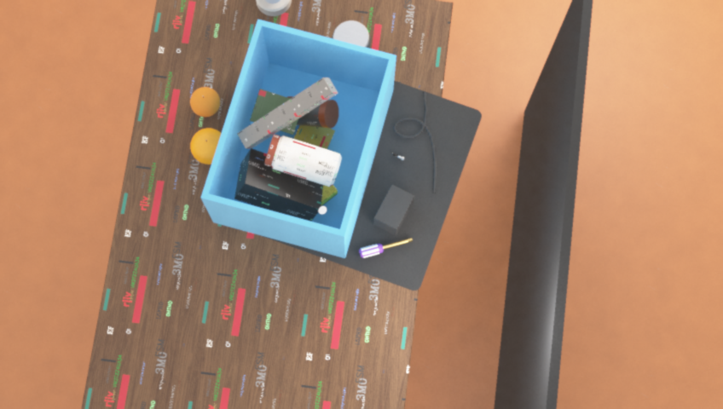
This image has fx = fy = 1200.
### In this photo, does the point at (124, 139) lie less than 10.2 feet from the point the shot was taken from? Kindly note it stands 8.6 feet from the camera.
yes

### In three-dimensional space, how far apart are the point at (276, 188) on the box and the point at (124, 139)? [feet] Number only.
2.7

